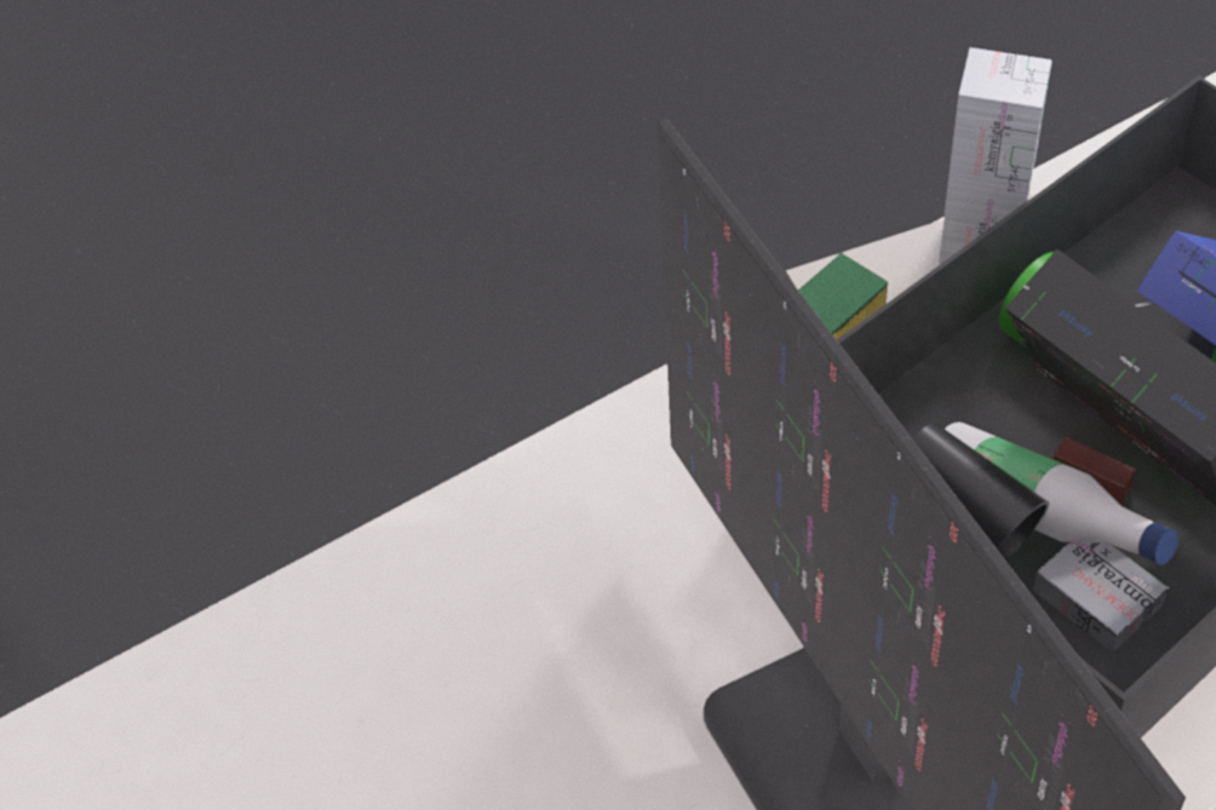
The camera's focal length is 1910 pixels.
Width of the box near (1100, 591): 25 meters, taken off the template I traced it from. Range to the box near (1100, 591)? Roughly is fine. It's about 1.6 meters away.
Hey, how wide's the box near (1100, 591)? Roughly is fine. About 0.1 meters, going by the photo. Is 25 meters a typo?
